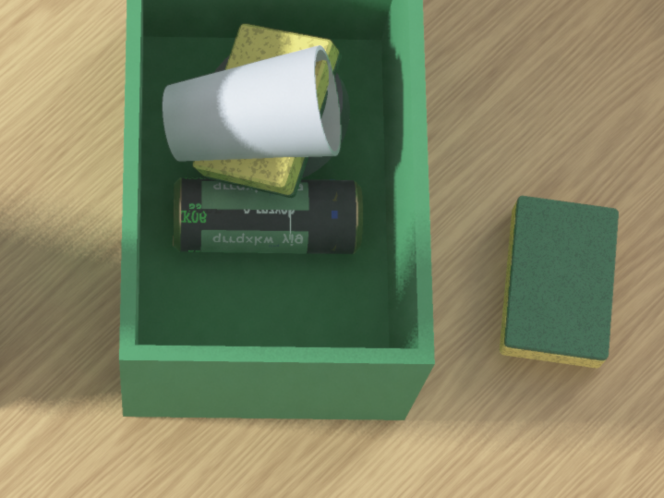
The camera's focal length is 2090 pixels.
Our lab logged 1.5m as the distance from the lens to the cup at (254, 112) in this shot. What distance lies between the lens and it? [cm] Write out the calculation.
Depth = 150.0 cm (from the question)
There's nothing to calculate: the depth is 150.0 cm.
